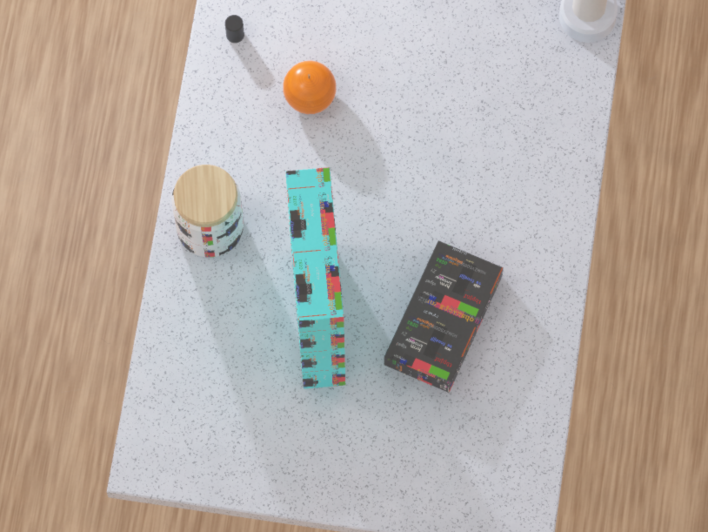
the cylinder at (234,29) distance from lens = 4 metres
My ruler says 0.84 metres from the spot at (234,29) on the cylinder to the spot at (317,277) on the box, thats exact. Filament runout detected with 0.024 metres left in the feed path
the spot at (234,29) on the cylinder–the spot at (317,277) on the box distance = 0.84 metres
